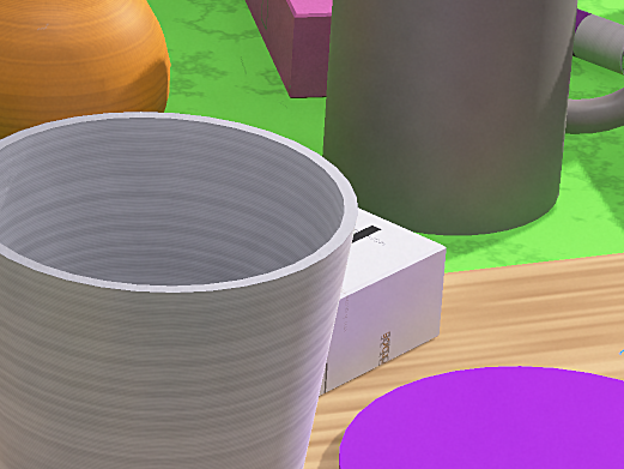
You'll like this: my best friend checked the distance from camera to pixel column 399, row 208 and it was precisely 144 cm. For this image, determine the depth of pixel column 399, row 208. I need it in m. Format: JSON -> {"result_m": 1.44}
